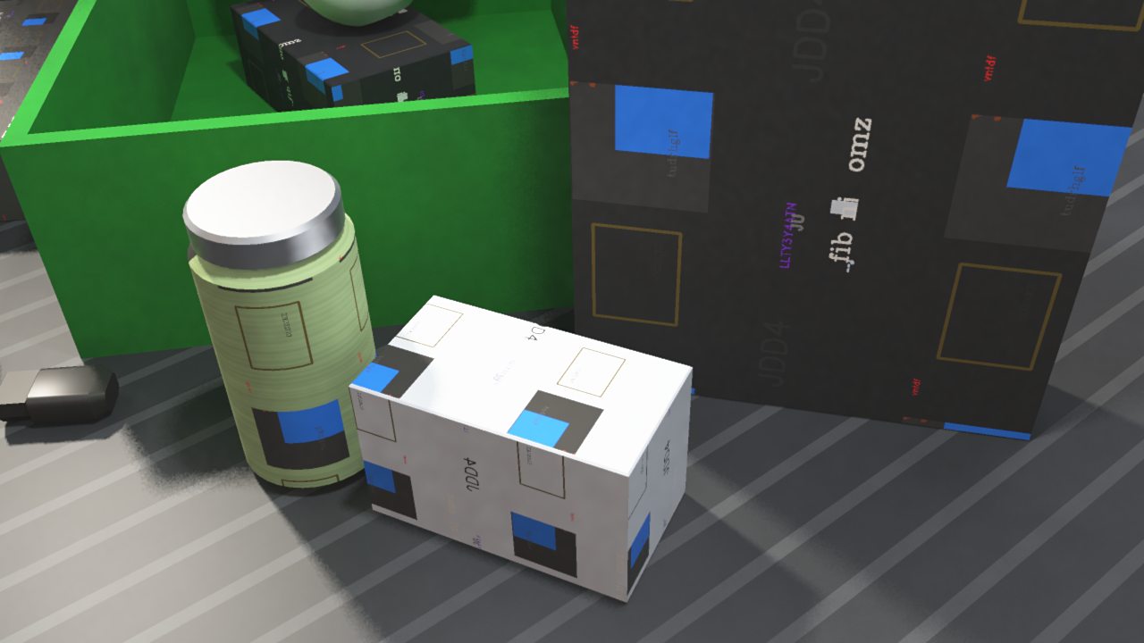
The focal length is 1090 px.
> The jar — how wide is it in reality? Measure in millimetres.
approx. 61 millimeters
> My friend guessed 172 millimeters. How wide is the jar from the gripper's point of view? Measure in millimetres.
approx. 61 millimeters
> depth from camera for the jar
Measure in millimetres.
approx. 408 millimeters
